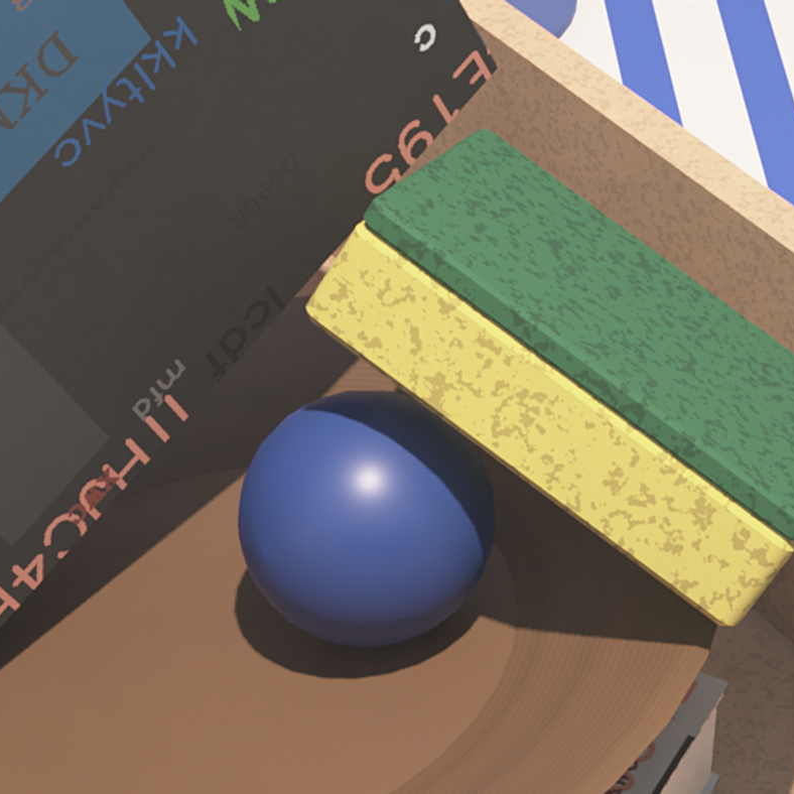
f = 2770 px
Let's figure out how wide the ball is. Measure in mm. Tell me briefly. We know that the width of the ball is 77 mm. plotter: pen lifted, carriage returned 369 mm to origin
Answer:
In reality, the ball is 77 mm wide.
